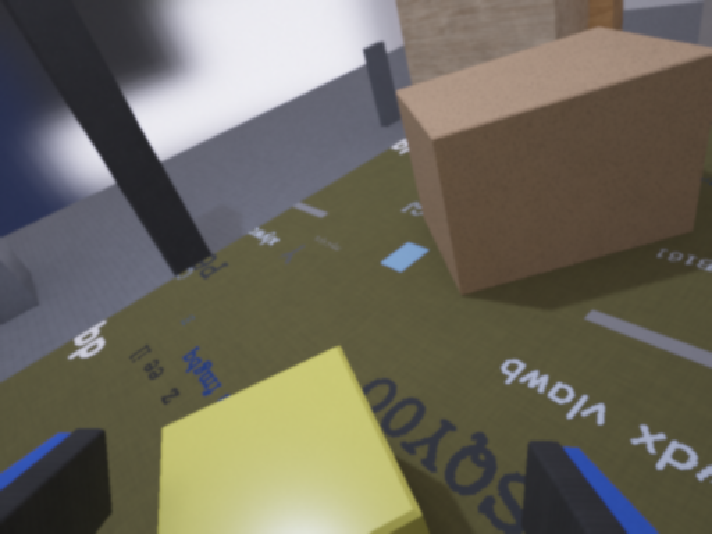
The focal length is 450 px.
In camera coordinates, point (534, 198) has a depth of 20 centimeters.
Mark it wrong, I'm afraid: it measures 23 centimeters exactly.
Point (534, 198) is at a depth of 23 centimeters.
